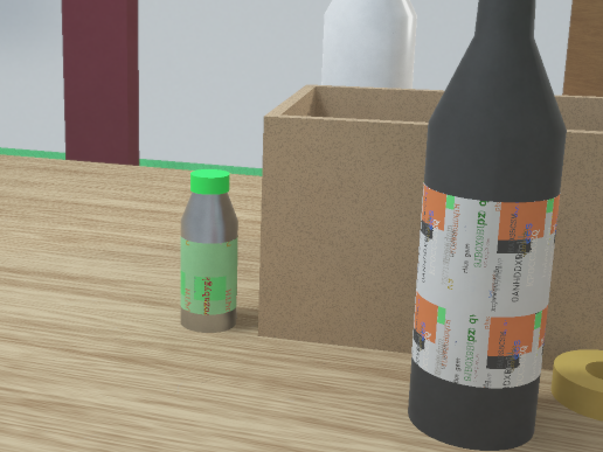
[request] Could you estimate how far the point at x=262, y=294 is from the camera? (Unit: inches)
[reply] Roughly 26.5 inches from the viewpoint.
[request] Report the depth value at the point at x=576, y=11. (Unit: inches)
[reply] I'd estimate 227.5 inches.
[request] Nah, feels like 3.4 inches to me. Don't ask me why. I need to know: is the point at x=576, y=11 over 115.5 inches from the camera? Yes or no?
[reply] Yes
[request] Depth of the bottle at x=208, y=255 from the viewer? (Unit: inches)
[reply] 26.2 inches from the camera.
